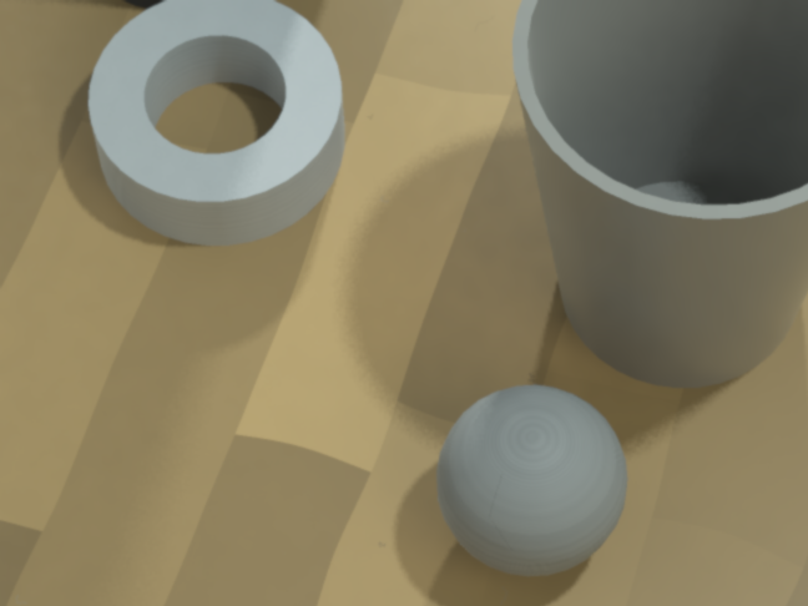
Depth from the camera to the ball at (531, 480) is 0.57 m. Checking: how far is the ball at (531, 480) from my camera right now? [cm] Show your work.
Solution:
Distance from the camera = 57.0 cm (as stated)
There's nothing to calculate: the depth is 57.0 cm.
